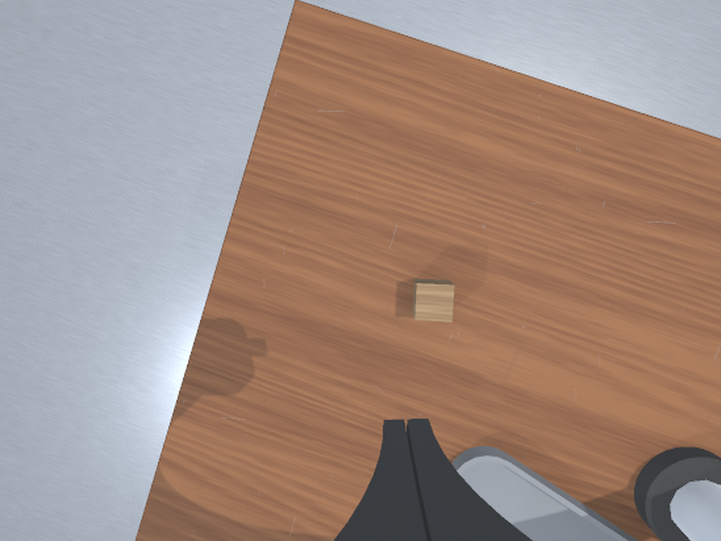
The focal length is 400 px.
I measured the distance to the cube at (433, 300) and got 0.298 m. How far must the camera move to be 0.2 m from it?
0.098 m.
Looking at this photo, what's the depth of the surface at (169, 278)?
Approximately 1.171 m.
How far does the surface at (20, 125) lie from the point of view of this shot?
Approximately 1.159 m.
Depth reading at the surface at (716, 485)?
Approximately 0.303 m.
